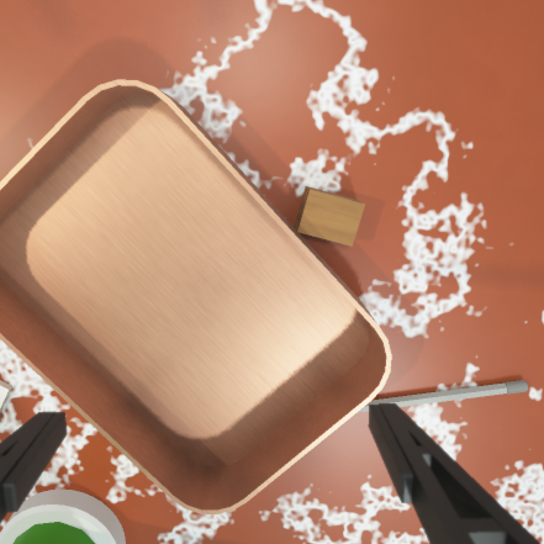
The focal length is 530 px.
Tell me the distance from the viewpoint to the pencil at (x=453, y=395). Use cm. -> 37.3 cm
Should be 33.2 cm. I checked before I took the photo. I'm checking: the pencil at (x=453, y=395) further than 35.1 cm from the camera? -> no
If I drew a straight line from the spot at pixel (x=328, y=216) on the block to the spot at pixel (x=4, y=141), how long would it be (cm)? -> 18.8 cm
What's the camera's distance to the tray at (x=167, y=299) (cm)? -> 31.6 cm
